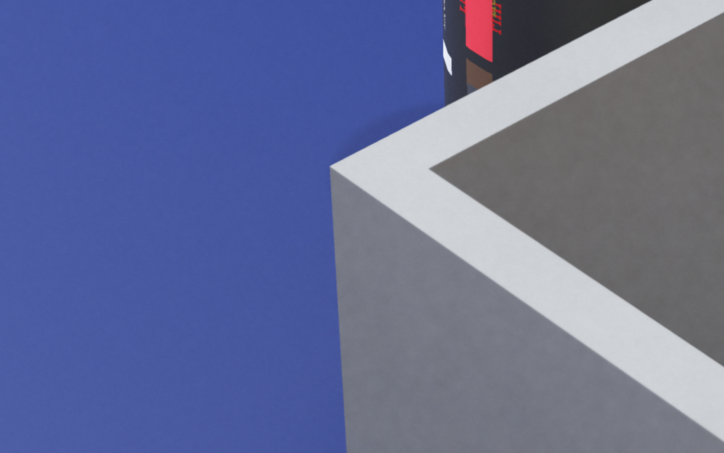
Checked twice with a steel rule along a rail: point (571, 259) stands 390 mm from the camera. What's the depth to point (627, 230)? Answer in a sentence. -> Point (627, 230) sits 397 mm from the camera.
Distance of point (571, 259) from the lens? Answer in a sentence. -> The distance from the camera to point (571, 259) is 390 mm.
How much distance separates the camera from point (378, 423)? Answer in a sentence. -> In camera coordinates, point (378, 423) has a depth of 379 mm.
